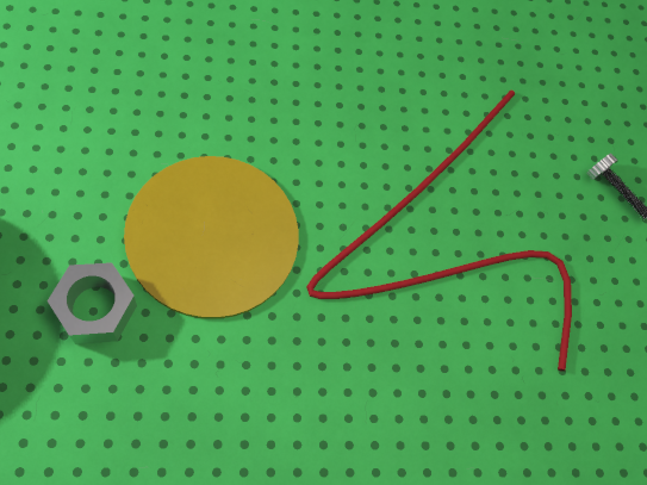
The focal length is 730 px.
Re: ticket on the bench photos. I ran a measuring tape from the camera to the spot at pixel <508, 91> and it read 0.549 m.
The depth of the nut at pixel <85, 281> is 0.434 m.
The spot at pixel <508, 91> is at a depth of 0.549 m.
